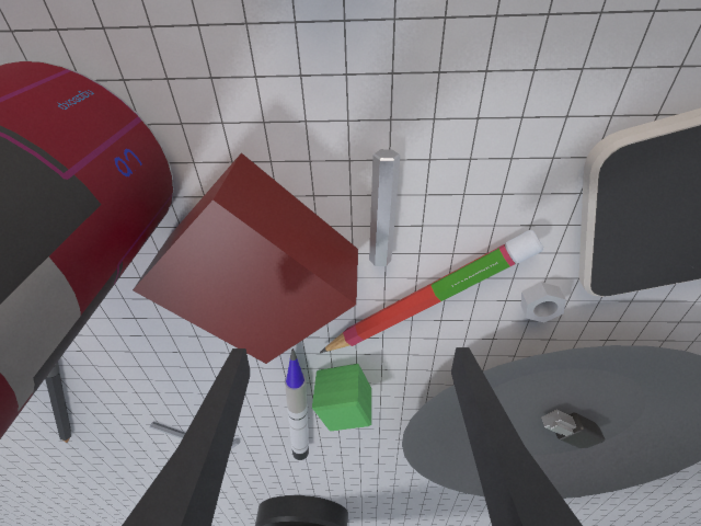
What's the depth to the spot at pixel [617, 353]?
Approximately 0.175 metres
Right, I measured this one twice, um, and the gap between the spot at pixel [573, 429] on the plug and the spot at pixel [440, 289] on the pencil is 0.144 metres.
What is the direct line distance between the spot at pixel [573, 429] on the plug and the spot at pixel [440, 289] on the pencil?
0.144 metres
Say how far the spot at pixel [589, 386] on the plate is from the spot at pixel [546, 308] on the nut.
Approximately 0.077 metres
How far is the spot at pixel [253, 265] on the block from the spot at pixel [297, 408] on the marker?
Approximately 0.131 metres
